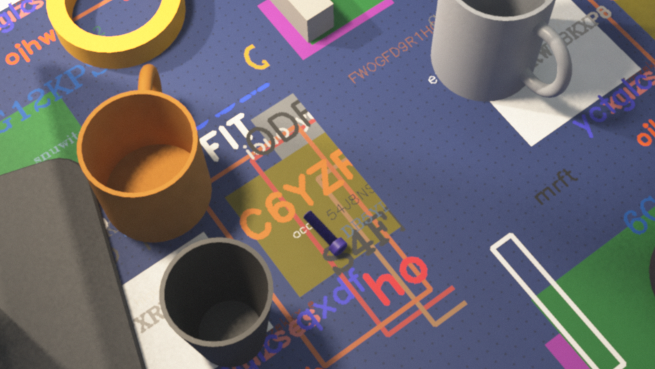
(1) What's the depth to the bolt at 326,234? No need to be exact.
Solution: roughly 0.71 m
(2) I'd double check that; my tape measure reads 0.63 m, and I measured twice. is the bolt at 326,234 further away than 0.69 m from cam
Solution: no
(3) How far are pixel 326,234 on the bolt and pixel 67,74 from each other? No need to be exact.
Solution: roughly 0.21 m
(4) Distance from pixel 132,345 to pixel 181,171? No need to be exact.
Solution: roughly 0.11 m
